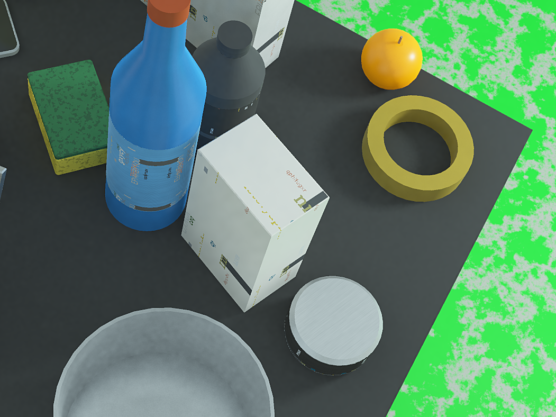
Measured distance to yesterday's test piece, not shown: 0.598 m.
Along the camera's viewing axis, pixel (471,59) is 2.007 m out.
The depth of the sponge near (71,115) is 1.027 m.
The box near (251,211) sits 0.87 m from the camera.
